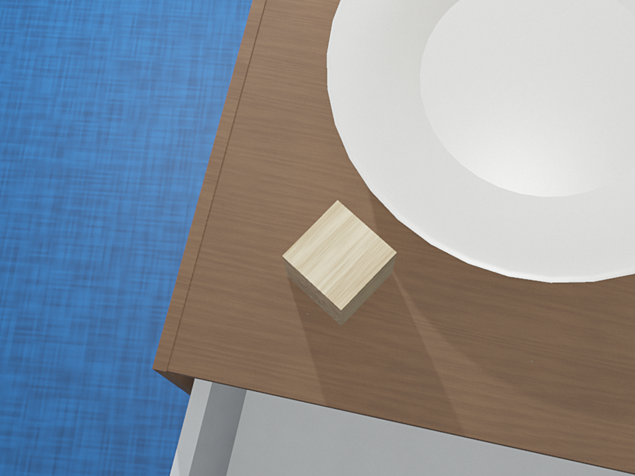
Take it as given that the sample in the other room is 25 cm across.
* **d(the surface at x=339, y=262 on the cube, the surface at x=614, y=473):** 25 cm
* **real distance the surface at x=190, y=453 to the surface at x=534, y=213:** 18 cm
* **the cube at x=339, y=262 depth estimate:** 34 cm
